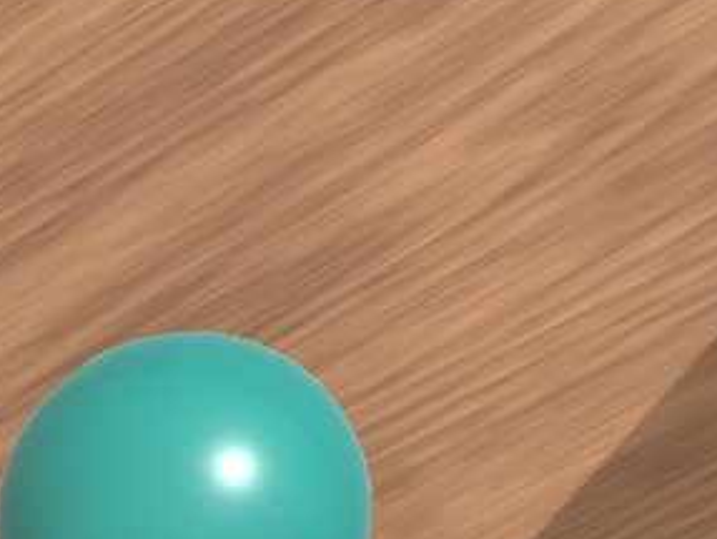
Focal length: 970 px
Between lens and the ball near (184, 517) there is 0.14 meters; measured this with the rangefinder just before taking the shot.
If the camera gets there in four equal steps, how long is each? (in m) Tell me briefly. That would be 0.035 meters.
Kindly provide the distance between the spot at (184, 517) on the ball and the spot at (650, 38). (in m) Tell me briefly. 0.12 meters
